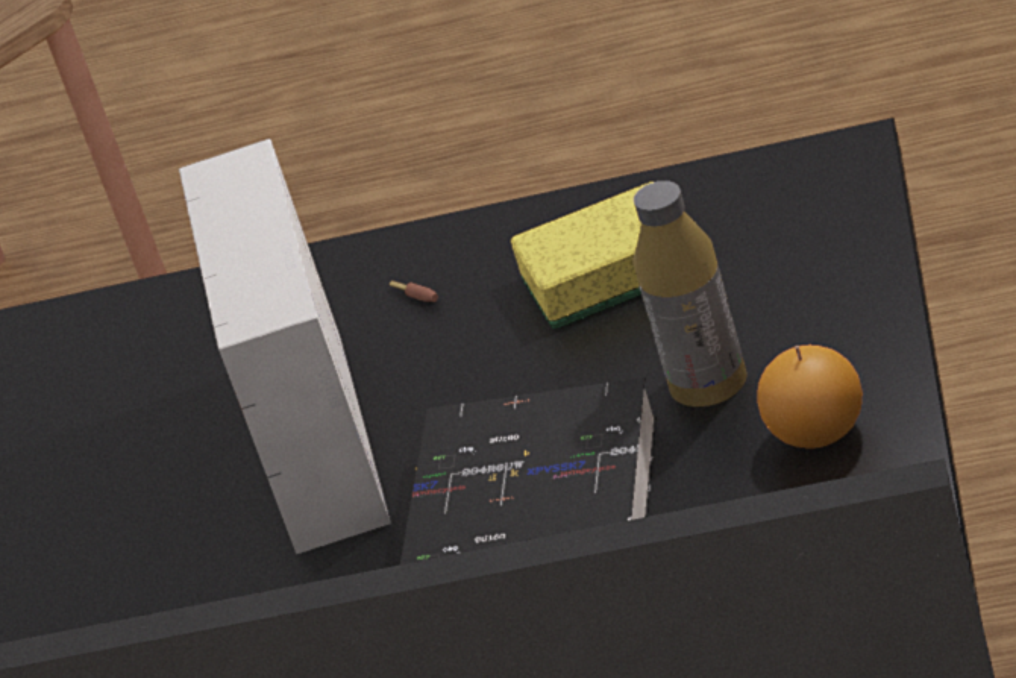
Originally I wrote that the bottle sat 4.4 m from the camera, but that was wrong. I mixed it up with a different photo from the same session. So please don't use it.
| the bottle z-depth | 2.19 m |
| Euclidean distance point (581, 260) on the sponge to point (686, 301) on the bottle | 0.16 m |
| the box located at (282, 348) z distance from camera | 2.14 m |
